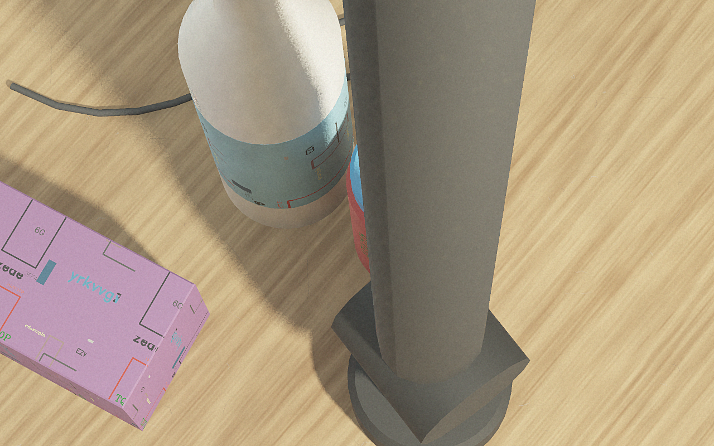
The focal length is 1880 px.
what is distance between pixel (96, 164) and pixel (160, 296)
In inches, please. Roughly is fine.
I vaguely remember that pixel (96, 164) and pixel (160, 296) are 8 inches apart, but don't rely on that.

5 inches

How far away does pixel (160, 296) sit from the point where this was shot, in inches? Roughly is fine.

38 inches

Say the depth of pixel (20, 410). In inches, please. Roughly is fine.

40 inches

